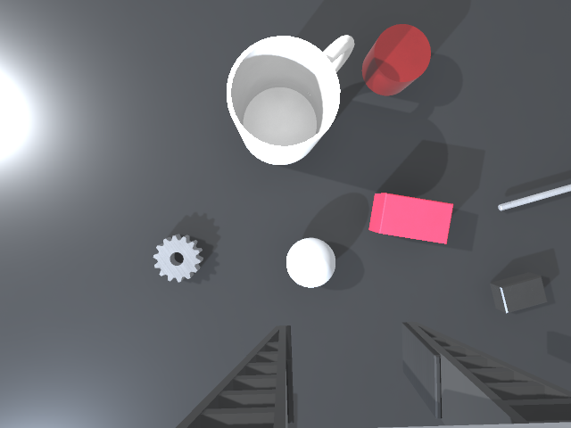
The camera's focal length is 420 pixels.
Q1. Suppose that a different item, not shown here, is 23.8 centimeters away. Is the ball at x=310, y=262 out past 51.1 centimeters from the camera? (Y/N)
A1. N

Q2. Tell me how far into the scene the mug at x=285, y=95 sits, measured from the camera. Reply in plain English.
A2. Somewhere near 37.3 centimeters.

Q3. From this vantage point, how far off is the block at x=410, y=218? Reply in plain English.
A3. About 34.6 centimeters.

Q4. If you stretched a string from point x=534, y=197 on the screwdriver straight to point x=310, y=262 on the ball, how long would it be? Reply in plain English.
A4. Looks like 21.2 centimeters.

